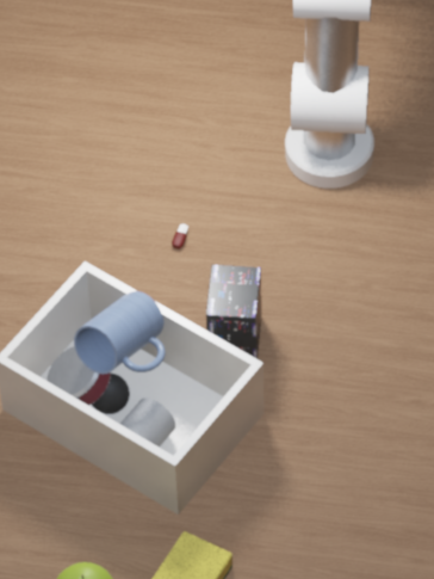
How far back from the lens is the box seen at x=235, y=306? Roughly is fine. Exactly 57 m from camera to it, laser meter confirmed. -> Roughly 4.1 m. The 57 m figure must have the wrong number or unit.
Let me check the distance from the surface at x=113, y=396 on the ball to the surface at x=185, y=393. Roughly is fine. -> About 0.1 m
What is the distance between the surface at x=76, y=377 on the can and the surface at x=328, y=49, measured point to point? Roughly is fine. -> About 0.6 m
